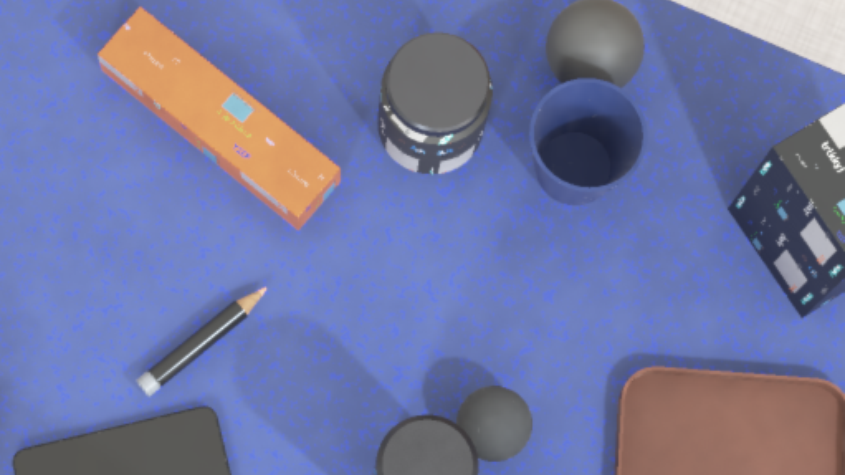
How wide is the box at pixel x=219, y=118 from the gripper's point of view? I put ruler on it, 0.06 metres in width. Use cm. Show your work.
Real span: about 6.0 cm (given)
Answer: 6.0 cm
